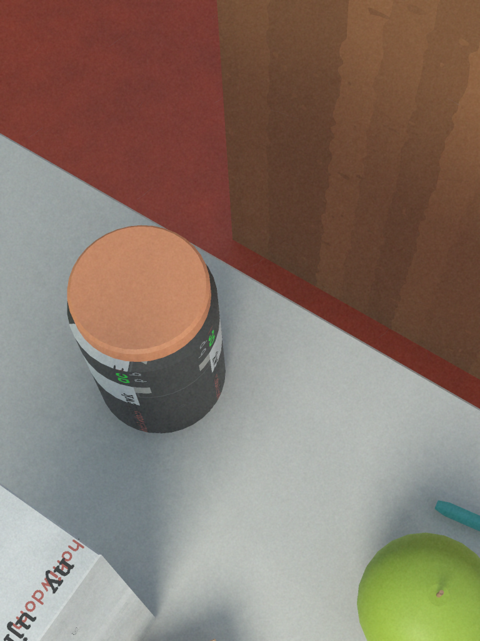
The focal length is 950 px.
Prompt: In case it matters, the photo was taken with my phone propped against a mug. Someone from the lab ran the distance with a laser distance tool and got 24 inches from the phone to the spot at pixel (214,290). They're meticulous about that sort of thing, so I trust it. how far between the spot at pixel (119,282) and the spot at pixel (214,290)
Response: 2.4 inches.

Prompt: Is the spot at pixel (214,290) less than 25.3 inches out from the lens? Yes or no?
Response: Yes.

